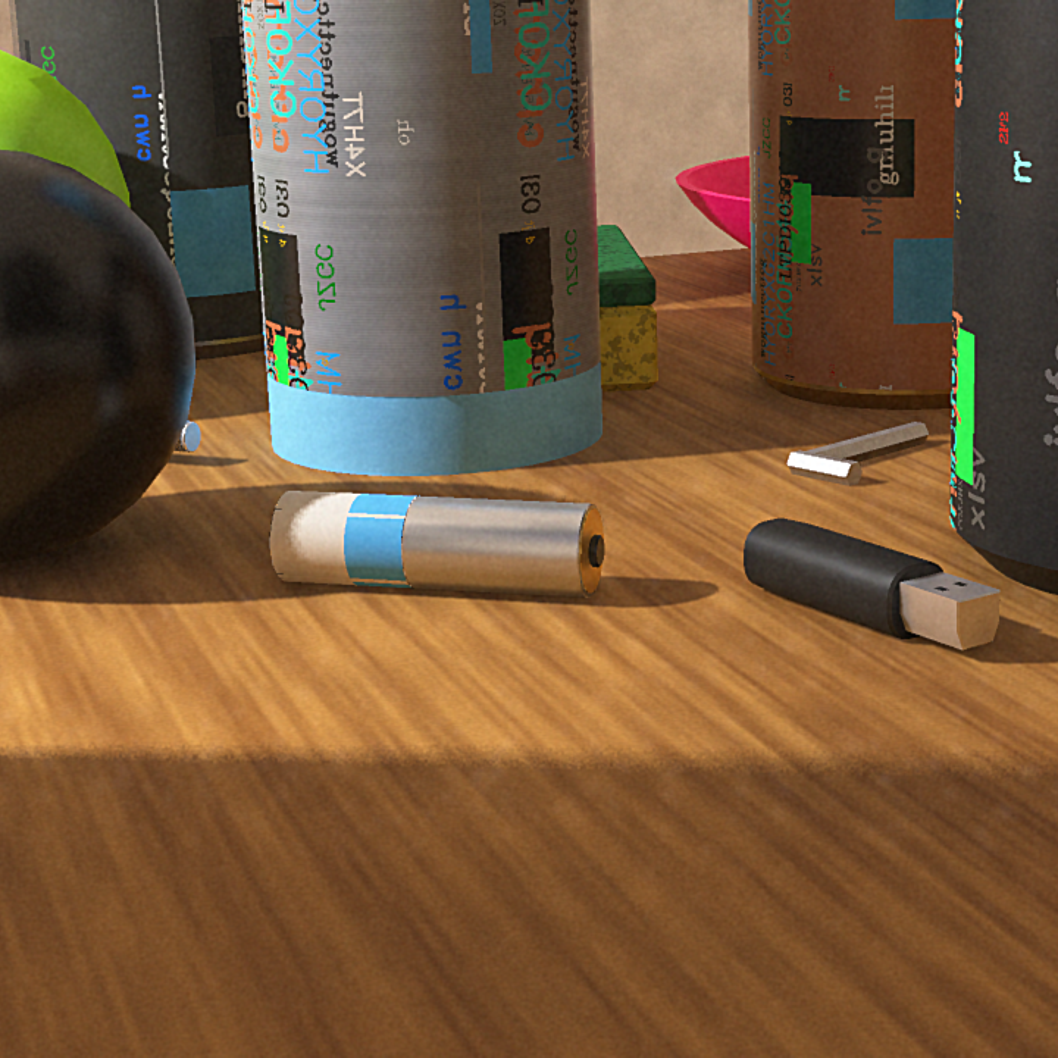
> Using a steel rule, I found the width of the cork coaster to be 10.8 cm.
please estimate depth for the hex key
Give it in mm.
426 mm.
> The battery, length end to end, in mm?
52 mm.
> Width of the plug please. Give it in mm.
12 mm.
